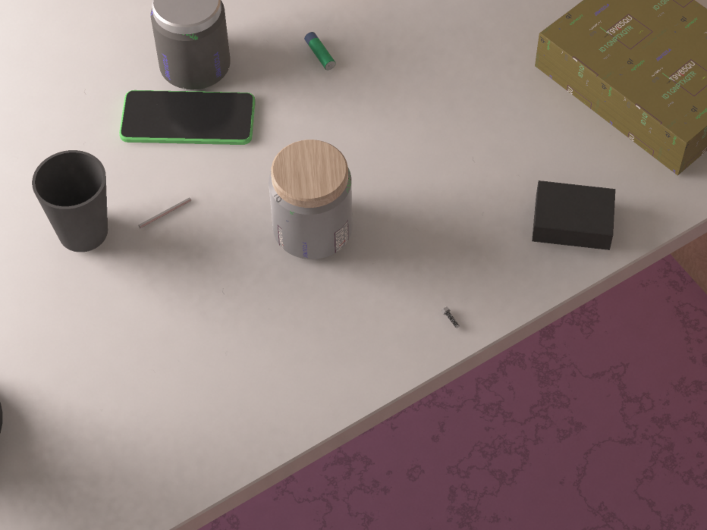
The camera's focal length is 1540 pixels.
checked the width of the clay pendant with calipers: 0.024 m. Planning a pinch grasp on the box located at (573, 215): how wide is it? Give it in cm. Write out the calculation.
Distance from the camera ≈ 159.8 cm
Edge pixels: (535, 211), (613, 219)
Apparent span = sqrt((613 - 535)^2 + (219 - 211)^2) = 78 px
Physical span = distance from the camera * apparent span / focal length = 159.8 * 78 / 1540 = 8.1 cm
